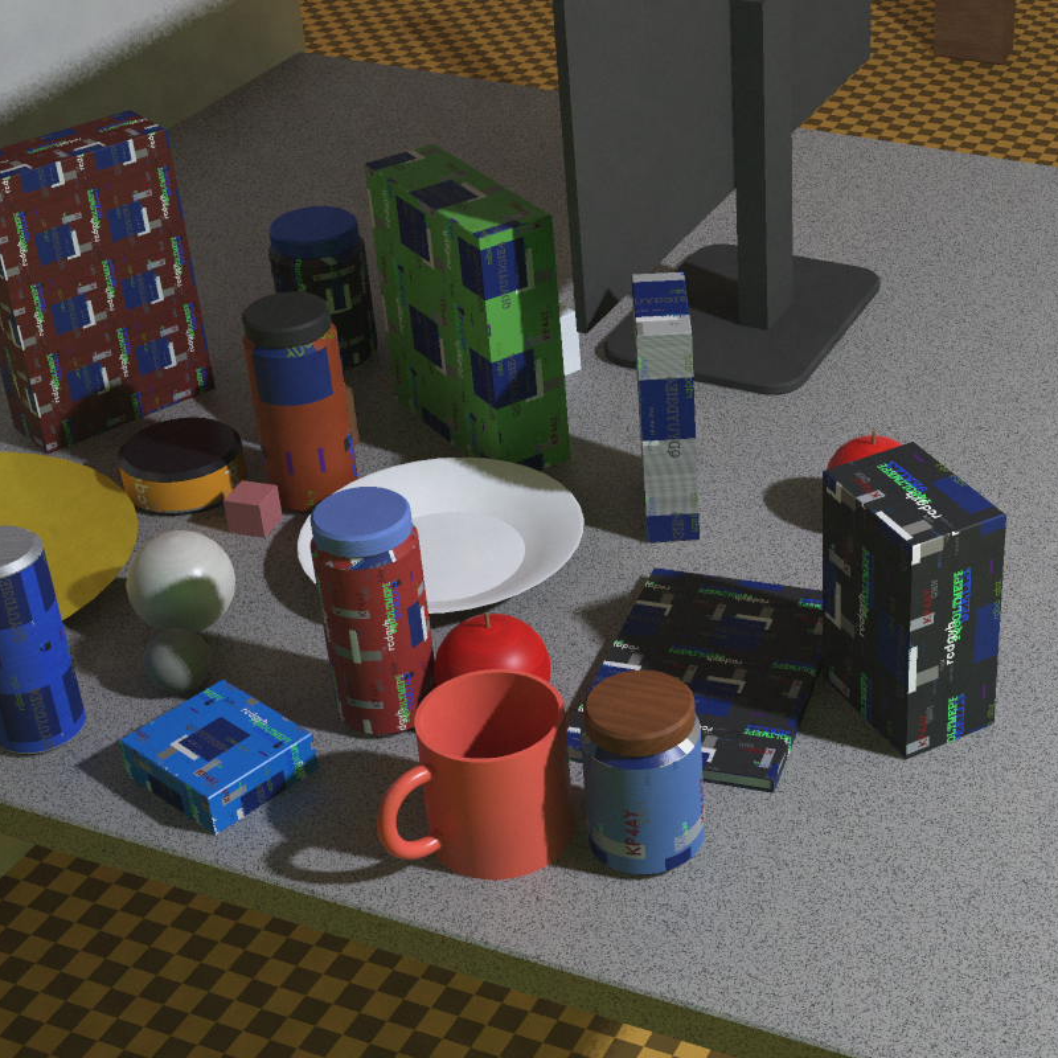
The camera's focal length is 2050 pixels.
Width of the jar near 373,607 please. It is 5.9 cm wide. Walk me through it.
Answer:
True size ≈ 5.9 cm (given)
So the width is 5.9 cm.
